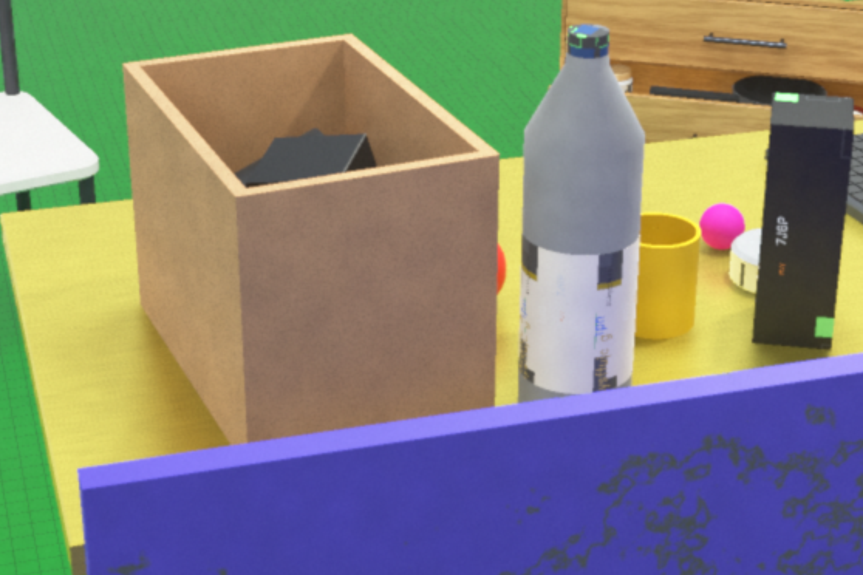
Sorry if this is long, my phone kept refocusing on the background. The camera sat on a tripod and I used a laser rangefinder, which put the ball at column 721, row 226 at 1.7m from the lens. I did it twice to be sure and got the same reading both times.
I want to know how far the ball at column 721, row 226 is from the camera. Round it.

1.7m.

